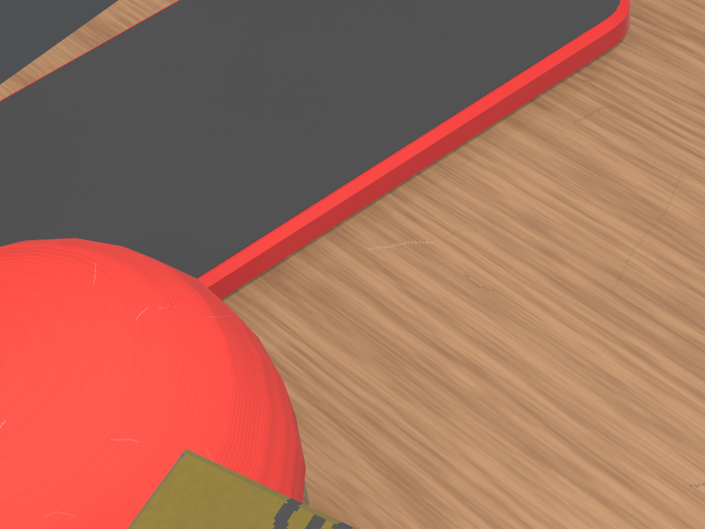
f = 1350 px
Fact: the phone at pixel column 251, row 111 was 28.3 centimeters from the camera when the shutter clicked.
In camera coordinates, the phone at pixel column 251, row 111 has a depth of 28.3 centimeters.
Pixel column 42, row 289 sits 18.3 centimeters from the camera.
